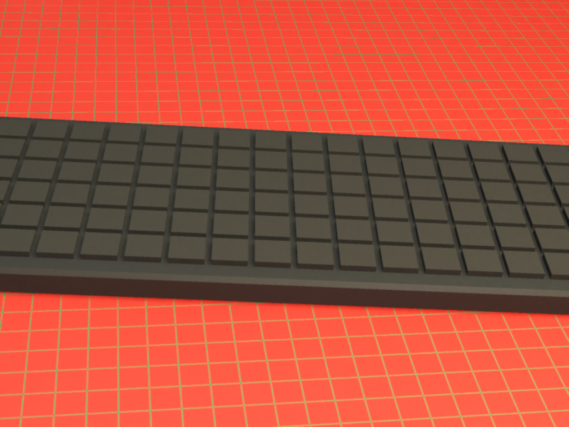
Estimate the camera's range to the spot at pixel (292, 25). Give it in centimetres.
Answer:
Somewhere near 67.9 cm.
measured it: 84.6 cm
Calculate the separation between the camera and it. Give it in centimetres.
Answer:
It's 84.6 cm away.
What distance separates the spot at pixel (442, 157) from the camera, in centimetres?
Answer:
Depth: 64.9 cm.
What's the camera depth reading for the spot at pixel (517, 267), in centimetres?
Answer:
It's 55.7 cm away.
